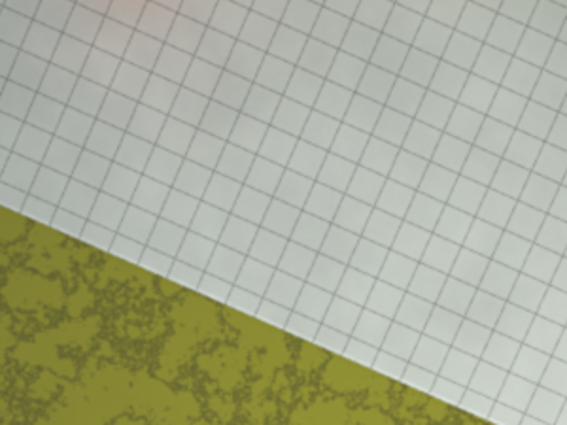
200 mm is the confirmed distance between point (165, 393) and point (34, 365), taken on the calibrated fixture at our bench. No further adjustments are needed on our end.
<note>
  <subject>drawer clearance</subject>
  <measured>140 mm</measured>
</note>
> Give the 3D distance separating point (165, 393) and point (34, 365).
200 mm.
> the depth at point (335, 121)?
About 413 mm.
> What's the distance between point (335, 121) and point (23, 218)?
About 873 mm.
